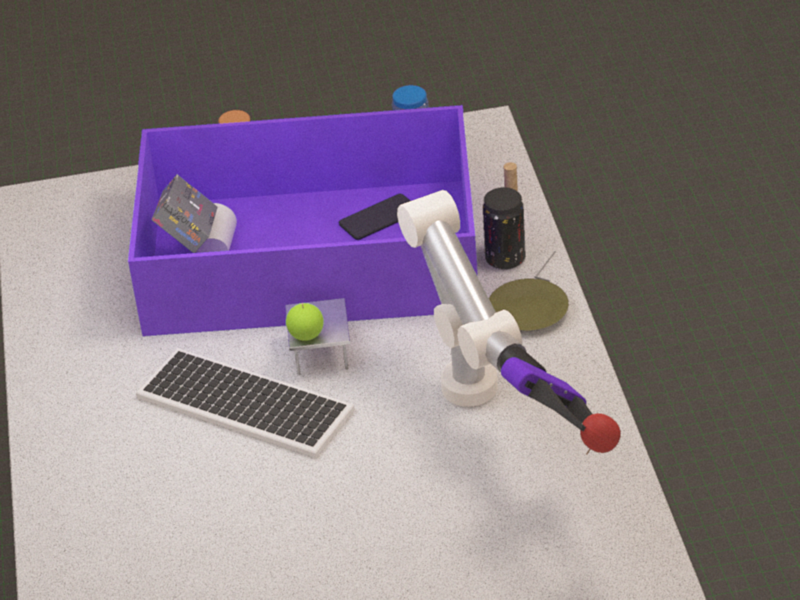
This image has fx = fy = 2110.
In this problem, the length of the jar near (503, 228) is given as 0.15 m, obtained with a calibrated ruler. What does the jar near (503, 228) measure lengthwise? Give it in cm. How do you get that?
Physical size: about 15.0 cm (your figure)
No estimate is needed, so the answer is 15.0 cm.
